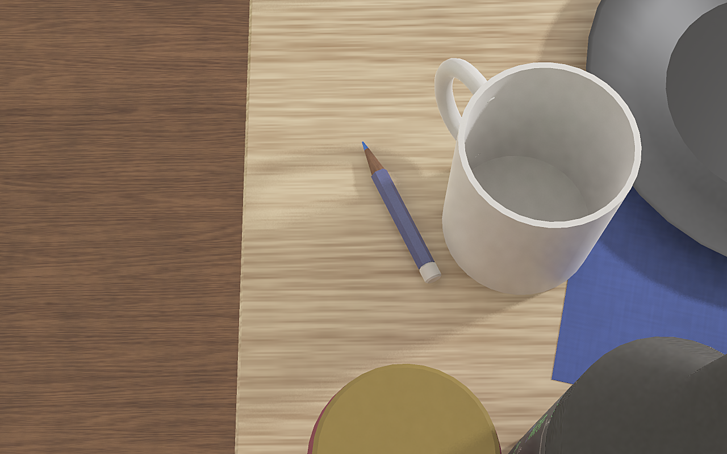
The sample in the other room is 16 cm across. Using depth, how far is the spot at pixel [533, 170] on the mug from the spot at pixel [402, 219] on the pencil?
8.3 cm
